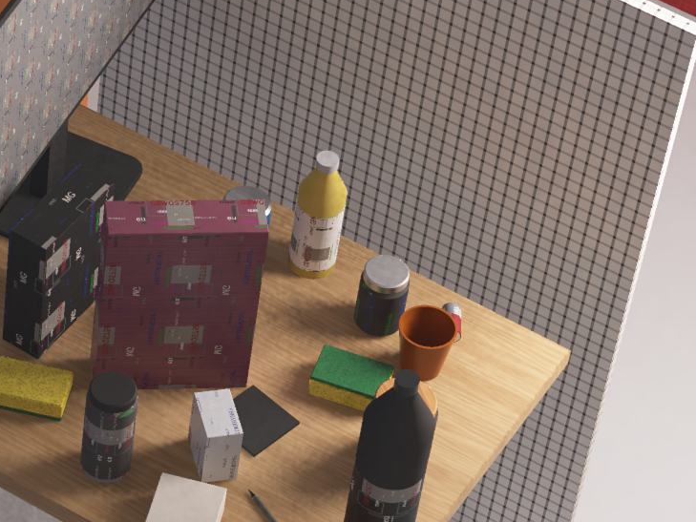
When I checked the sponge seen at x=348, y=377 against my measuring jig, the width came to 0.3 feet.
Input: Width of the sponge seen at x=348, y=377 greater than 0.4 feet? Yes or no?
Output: No
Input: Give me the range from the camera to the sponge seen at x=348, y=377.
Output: About 15.1 feet
